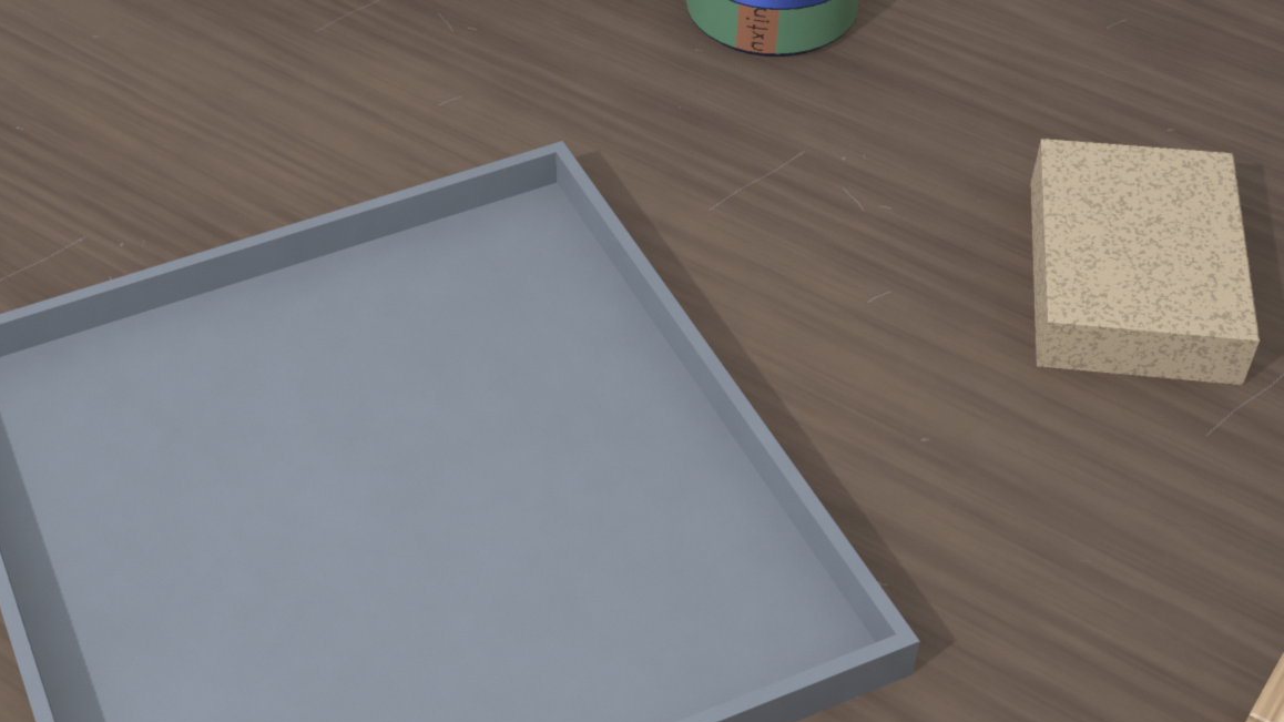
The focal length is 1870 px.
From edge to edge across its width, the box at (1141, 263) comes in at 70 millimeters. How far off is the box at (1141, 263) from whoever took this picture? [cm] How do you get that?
Physical size ≈ 7.0 cm (from the question)
Edge pixels: (1033, 253), (1249, 270)
Size in pixels = sqrt((1249 - 1033)^2 + (270 - 253)^2) = 217 px
Distance from the camera = focal length * physical size / size in pixels = 1870 * 7.0 / 217 = 60.3 cm
